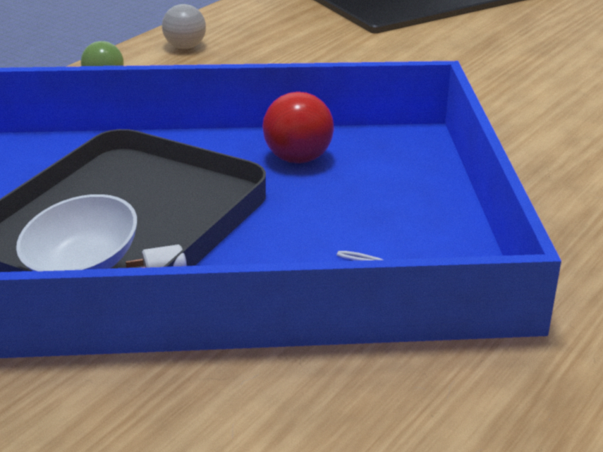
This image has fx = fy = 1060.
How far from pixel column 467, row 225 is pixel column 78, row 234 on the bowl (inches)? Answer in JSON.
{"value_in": 14.4}

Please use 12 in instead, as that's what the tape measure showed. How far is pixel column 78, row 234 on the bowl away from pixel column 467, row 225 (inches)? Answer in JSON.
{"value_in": 12}

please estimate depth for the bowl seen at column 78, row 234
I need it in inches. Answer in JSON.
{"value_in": 30.5}

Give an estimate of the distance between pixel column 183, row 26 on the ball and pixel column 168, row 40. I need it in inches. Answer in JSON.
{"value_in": 1.1}

